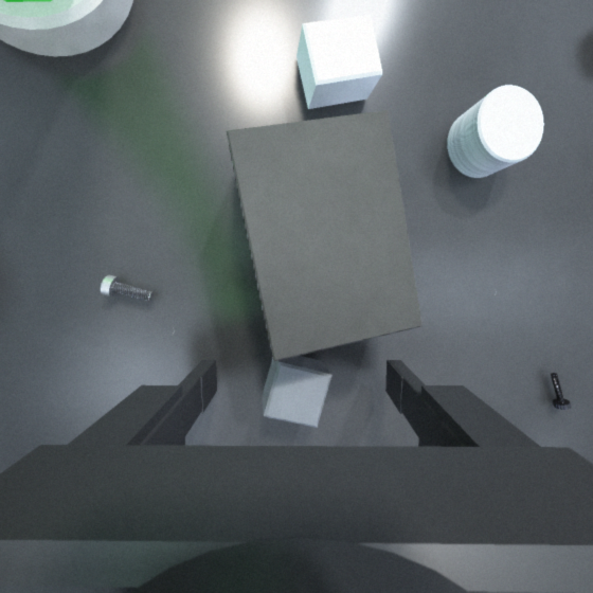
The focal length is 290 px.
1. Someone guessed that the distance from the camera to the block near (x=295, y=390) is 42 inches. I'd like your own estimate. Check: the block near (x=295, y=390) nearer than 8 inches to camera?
Yes.
